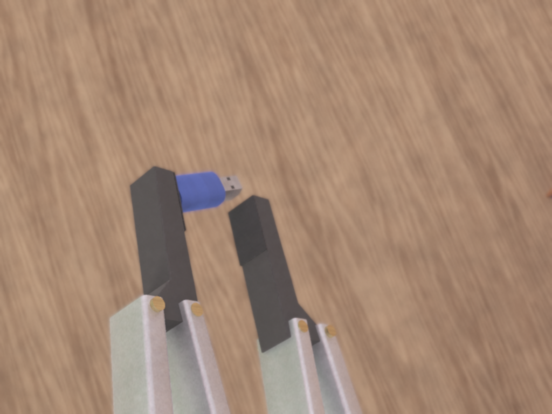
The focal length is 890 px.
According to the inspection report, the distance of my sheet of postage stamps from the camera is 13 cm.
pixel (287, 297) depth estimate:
31.3 cm.
